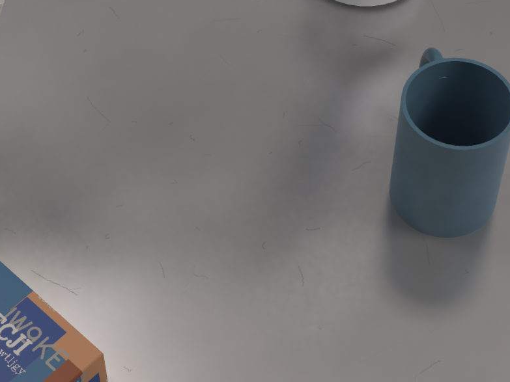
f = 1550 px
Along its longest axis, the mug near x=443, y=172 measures 0.129 meters.
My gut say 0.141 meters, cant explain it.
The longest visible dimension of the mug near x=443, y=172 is 0.129 meters.
